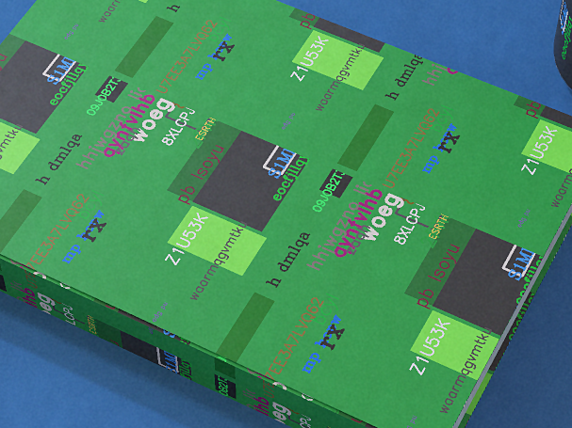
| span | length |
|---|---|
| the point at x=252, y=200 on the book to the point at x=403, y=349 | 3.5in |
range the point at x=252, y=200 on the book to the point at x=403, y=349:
3.5in
